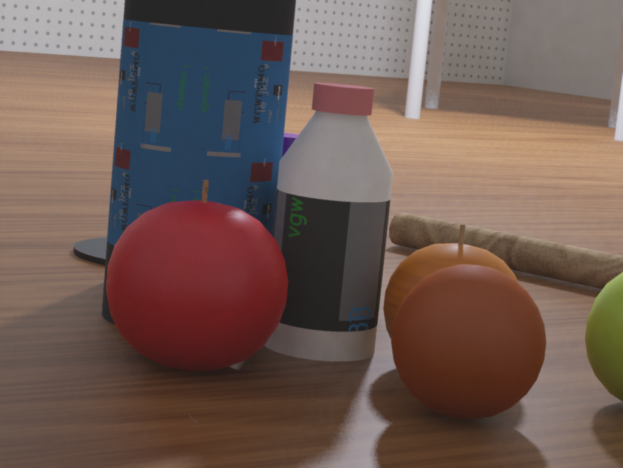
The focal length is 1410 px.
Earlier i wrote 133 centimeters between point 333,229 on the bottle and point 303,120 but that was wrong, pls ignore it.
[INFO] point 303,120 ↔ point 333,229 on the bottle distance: 159 centimeters.
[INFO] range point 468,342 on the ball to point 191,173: 19 centimeters.
